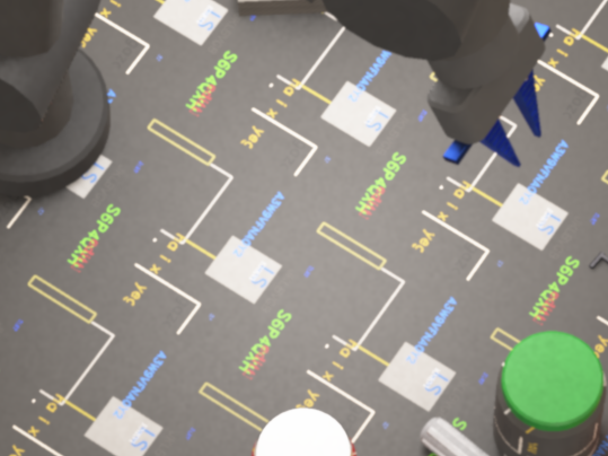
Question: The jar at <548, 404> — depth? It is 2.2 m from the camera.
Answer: It's 2.2 m.

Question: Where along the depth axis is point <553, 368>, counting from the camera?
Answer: The camera is 2.2 m from point <553, 368>.

